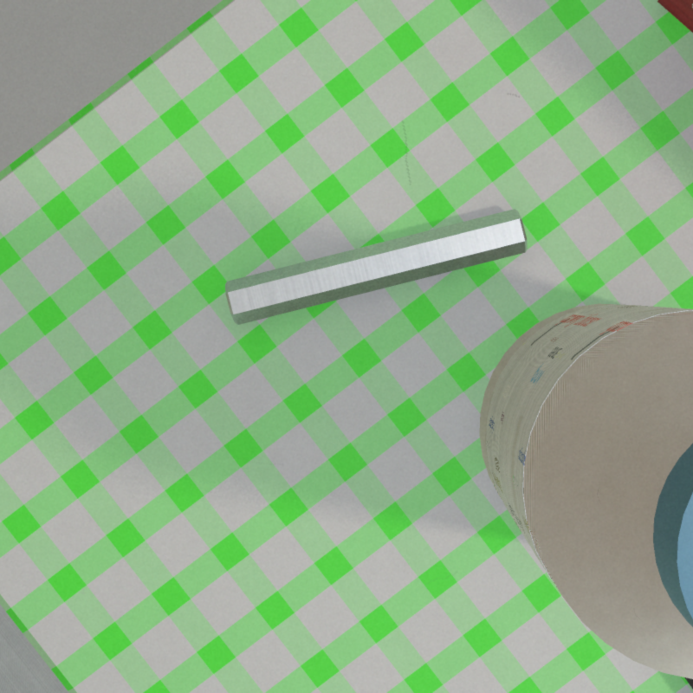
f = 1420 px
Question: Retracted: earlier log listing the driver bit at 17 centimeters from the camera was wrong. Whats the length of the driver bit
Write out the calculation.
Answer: Depth ~ 28.2 cm
Edges: (229, 304), (524, 229)
Span in pixels = sqrt((524 - 229)**2 + (304 - 229)**2) = 304 px
True span = depth * span in pixels / focal length = 28.2 * 304 / 1420 = 6.0 cm
